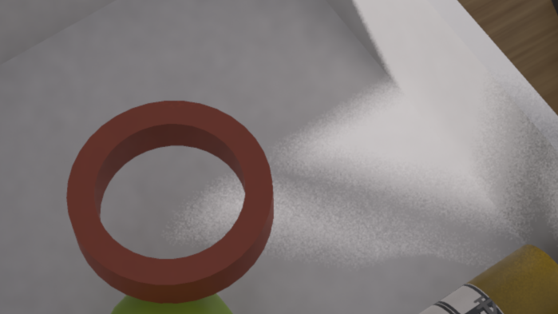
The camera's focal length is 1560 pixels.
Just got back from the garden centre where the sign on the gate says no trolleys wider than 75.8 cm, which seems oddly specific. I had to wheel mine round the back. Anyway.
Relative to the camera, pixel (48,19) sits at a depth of 93.5 cm.
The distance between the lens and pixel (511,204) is 86.5 cm.
